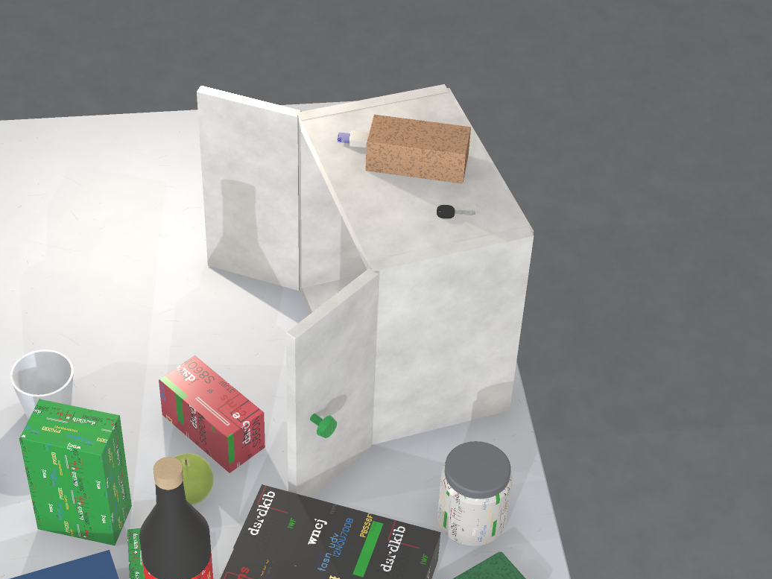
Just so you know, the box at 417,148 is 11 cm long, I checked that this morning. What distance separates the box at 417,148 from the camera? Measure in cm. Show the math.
Real size: about 11.0 cm (given)
Opposite edges: (366, 142), (468, 155)
Size in pixels = sqrt((468 - 366)^2 + (155 - 142)^2) = 103 px
Focal length: about 1600 px
Depth = focal length * real size / size in pixels = 1600 * 11.0 / 103 = 170.9 cm
